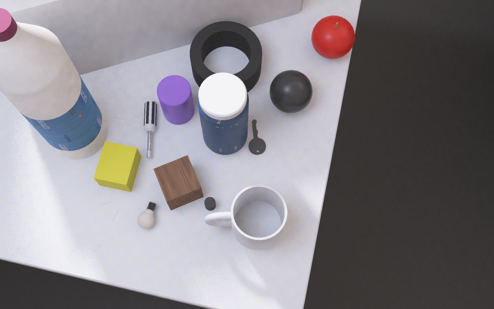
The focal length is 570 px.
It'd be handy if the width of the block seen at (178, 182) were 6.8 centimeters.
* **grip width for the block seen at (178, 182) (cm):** 5.1
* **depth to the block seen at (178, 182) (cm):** 78.7
